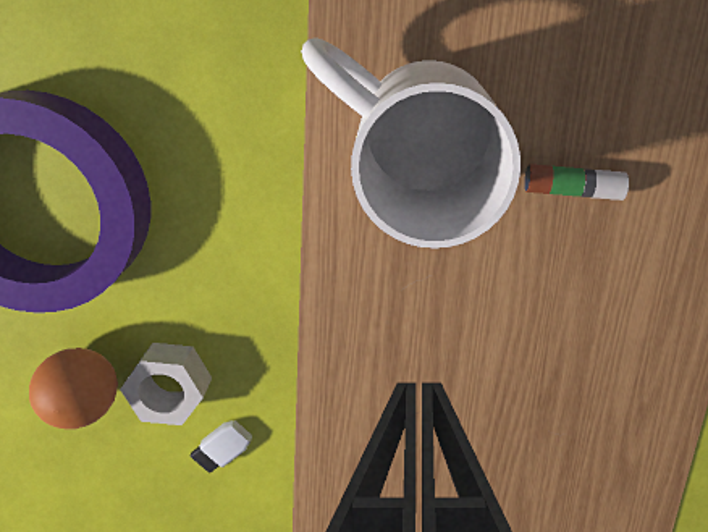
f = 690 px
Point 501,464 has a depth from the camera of 41.8cm.
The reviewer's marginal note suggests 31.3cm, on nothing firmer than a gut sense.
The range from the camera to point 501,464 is 41.8cm.
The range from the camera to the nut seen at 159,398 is 40.4cm.
